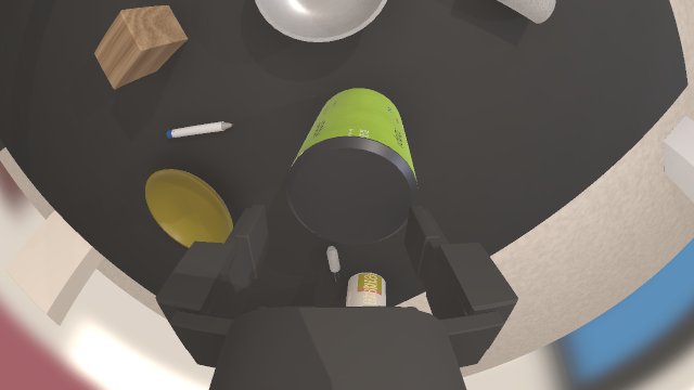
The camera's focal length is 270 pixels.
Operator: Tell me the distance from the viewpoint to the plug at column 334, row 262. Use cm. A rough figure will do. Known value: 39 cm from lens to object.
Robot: 39 cm
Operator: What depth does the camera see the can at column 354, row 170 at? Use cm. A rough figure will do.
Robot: about 16 cm
